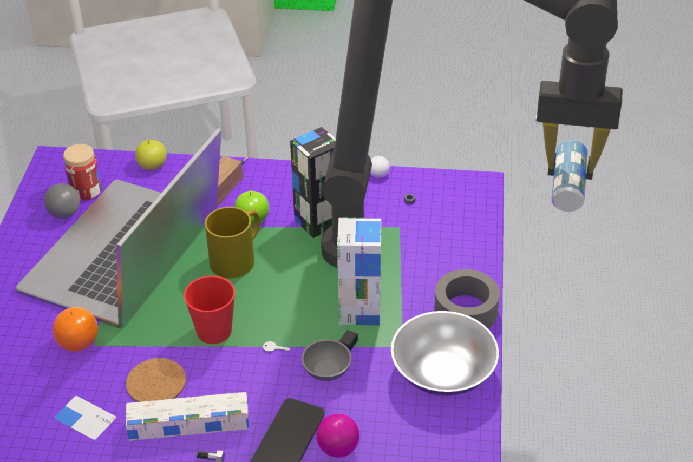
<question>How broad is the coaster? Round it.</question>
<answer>10 cm.</answer>
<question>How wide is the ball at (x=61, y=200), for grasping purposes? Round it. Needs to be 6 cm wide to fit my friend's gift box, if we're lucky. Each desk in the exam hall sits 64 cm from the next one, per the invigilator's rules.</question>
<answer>7 cm.</answer>
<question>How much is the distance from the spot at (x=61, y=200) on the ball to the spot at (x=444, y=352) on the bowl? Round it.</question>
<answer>78 cm.</answer>
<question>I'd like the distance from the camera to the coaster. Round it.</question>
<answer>195 cm.</answer>
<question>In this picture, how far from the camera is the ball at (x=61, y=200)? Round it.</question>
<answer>221 cm.</answer>
